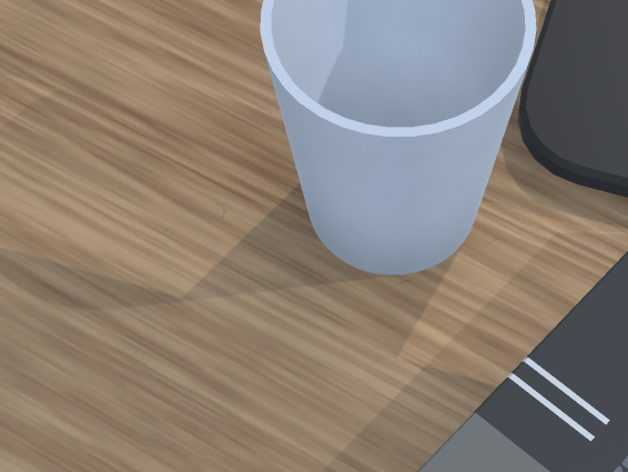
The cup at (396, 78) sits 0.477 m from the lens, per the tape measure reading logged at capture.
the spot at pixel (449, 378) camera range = 0.463 m
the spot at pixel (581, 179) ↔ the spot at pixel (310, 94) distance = 0.068 m
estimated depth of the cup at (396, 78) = 0.477 m
